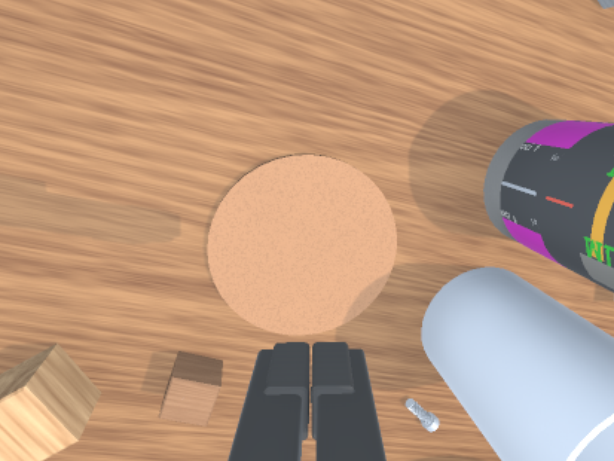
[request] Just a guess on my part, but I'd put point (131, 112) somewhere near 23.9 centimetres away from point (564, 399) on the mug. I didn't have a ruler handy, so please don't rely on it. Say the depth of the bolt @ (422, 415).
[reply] 24.3 centimetres.
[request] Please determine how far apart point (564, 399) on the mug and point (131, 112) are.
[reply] 19.7 centimetres.
